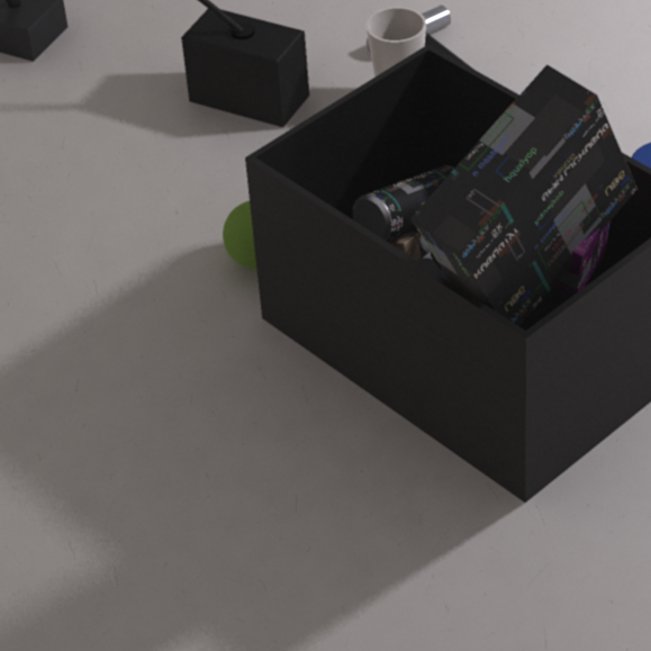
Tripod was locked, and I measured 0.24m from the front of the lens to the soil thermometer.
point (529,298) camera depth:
1.99m
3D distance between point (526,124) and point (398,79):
0.35m
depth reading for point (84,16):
2.69m
